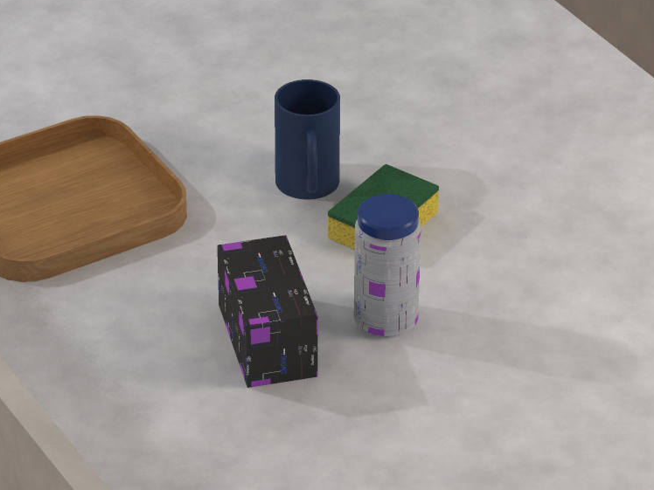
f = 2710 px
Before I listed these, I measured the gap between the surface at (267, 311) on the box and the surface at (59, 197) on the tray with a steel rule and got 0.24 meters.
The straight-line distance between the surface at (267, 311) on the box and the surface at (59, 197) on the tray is 0.24 meters.
